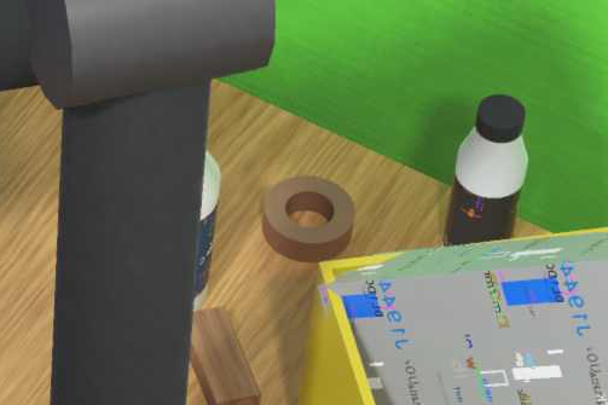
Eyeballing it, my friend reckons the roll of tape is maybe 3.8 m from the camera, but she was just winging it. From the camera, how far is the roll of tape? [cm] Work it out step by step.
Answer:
True size ≈ 5.7 cm
Opposite edges: (264, 213), (352, 225)
Apparent size = √((352 - 264)² + (225 - 213)²) = 89 px
Focal length ≈ 4370 px
Depth = focal length × true size / apparent size = 4370 × 5.7 / 89 = 279.9 cm
